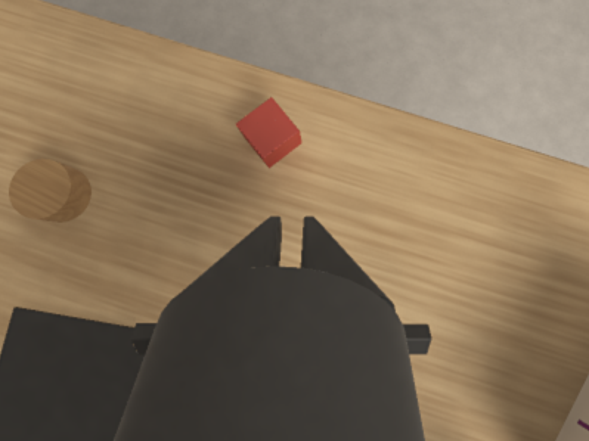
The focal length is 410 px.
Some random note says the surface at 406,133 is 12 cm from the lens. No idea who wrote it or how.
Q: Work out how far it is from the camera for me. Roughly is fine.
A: 24 cm
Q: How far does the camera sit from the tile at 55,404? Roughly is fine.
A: 24 cm
